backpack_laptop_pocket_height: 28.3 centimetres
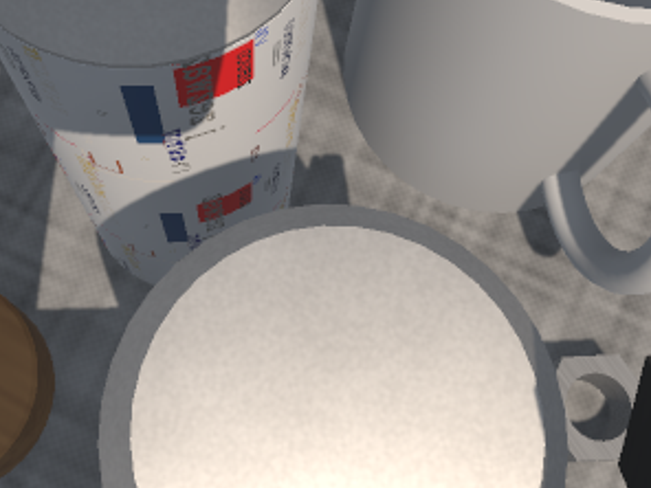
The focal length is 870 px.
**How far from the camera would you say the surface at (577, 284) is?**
24.3 centimetres

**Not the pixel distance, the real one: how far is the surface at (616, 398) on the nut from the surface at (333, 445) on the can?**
15.5 centimetres

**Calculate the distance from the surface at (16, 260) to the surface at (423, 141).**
11.3 centimetres

